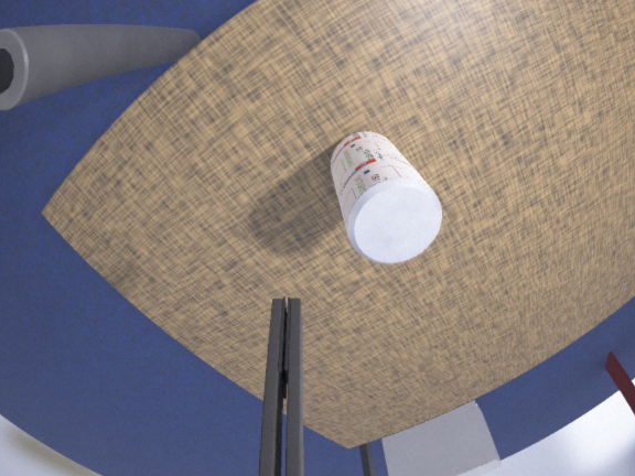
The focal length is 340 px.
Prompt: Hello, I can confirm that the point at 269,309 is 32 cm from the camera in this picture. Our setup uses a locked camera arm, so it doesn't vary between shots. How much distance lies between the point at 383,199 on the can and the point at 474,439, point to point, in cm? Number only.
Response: 174.7

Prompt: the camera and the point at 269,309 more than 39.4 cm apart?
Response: No.

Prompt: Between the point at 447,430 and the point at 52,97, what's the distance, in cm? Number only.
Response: 210.8

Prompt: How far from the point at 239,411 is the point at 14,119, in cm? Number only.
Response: 145

